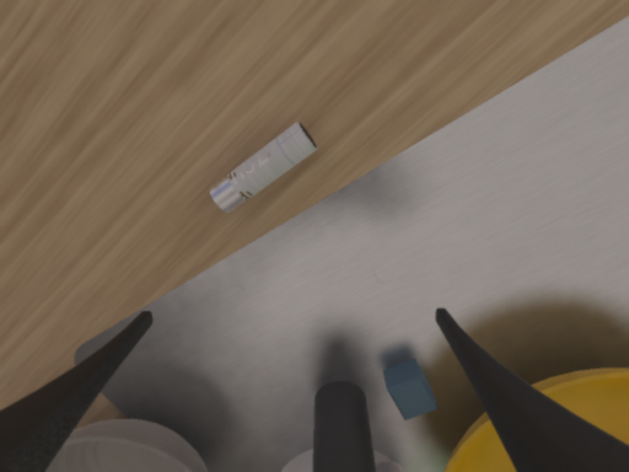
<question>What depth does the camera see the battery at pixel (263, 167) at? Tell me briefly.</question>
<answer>The depth is 6.4 in.</answer>
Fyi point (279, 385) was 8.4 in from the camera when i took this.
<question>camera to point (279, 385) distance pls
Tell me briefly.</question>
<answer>That's given as 8.4 in.</answer>
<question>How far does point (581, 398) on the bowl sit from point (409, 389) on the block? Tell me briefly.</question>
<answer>3.9 in</answer>
